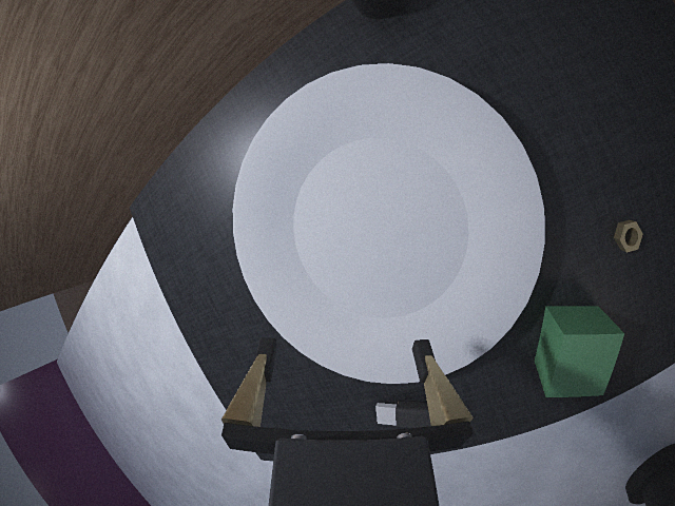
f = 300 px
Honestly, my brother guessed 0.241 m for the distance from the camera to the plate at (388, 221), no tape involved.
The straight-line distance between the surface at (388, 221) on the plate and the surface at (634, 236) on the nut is 0.187 m.
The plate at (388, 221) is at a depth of 0.207 m.
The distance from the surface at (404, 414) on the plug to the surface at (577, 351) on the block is 0.147 m.
